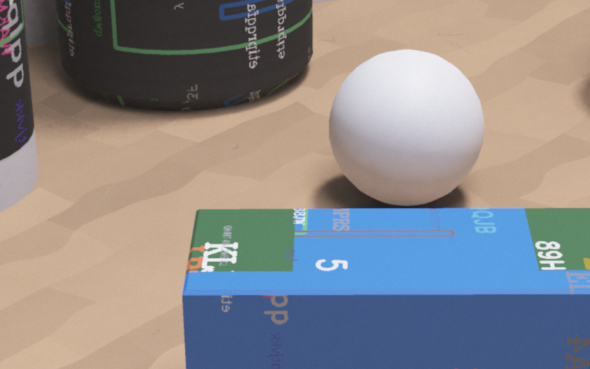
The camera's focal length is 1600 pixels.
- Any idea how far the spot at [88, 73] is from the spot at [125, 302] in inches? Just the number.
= 5
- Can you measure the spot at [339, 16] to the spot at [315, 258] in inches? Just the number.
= 10.8
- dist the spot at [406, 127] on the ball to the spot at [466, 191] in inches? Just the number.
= 1.7
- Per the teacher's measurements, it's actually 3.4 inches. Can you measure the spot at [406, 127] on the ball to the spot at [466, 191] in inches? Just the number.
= 3.4
